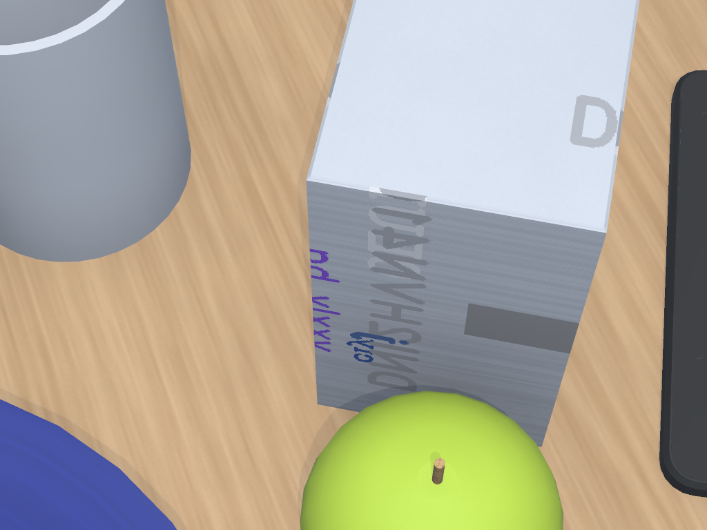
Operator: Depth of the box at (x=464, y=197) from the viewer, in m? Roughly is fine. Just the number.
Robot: 0.3
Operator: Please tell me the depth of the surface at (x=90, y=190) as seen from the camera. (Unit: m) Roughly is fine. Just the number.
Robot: 0.4
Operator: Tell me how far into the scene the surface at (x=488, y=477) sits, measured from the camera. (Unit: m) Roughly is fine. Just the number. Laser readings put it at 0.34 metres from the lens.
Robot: 0.34
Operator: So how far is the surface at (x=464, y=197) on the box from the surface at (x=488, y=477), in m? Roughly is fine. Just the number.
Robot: 0.07
